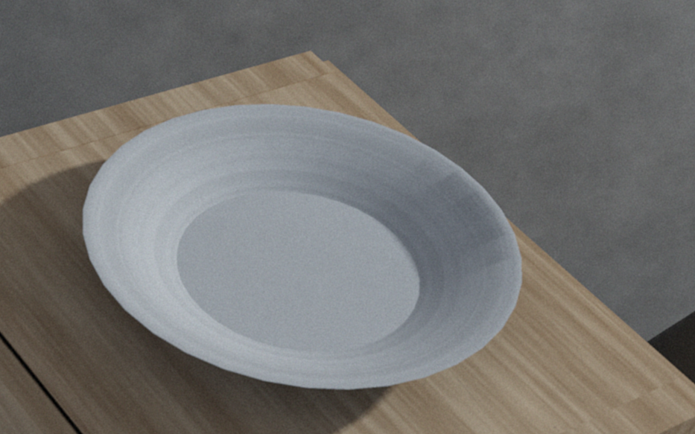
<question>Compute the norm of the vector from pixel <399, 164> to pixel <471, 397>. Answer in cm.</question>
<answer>11.7 centimeters</answer>
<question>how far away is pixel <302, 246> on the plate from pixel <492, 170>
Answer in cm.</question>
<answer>63.6 centimeters</answer>
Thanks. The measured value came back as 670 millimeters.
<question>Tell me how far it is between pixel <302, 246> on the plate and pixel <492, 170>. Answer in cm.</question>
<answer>67 centimeters</answer>
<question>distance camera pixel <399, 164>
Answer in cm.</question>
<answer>76.3 centimeters</answer>
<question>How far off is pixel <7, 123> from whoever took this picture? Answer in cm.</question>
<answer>122.1 centimeters</answer>
